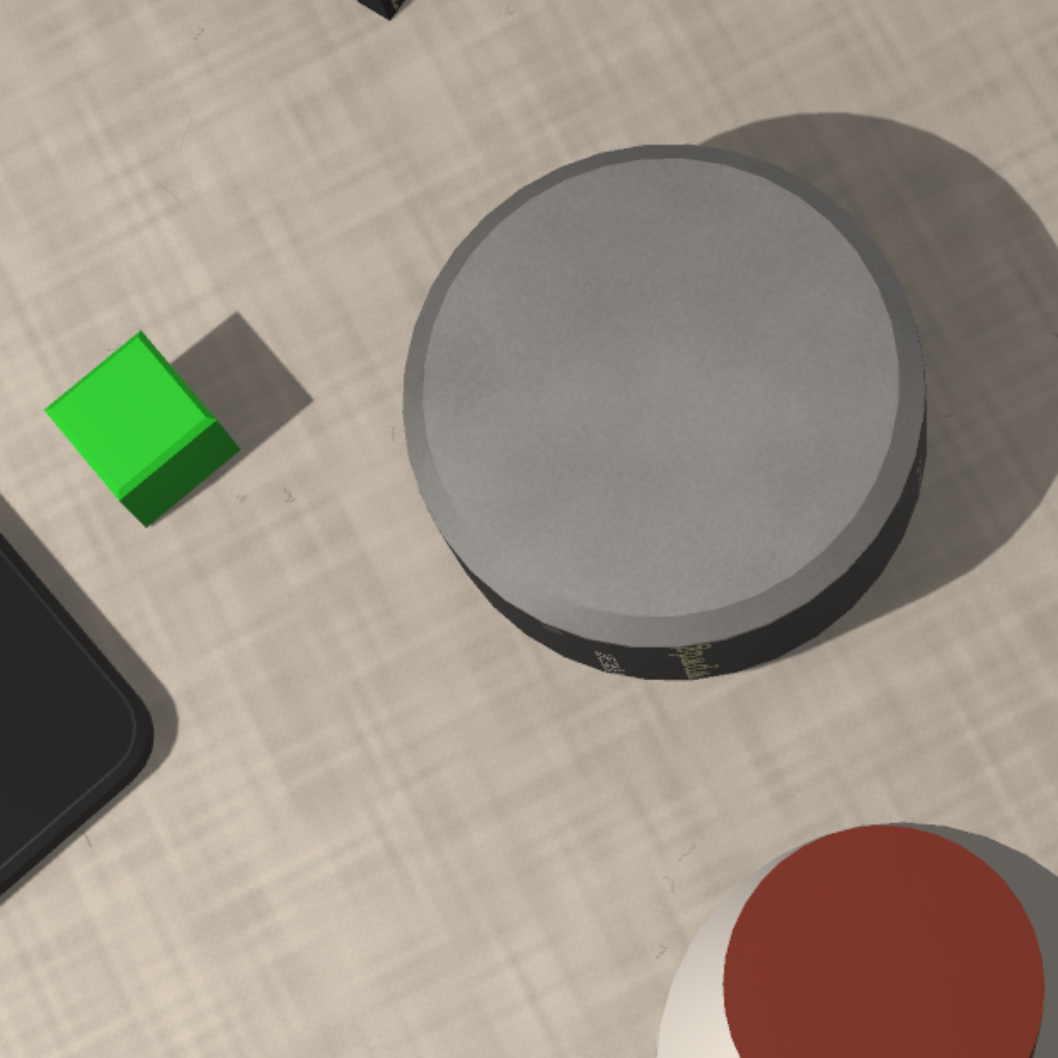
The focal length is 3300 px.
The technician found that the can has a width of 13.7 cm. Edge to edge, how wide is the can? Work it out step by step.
True span = 13.7 cm (your figure)
There's nothing to calculate: the width is 13.7 cm.
